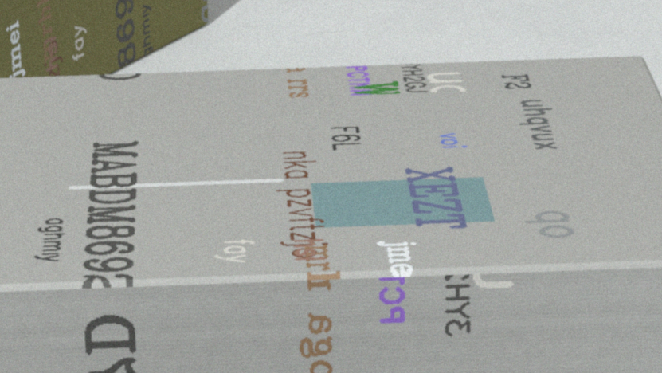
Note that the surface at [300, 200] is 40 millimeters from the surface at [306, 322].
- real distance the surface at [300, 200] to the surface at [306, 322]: 40 millimeters
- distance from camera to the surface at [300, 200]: 588 millimeters
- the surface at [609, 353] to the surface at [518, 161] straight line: 61 millimeters
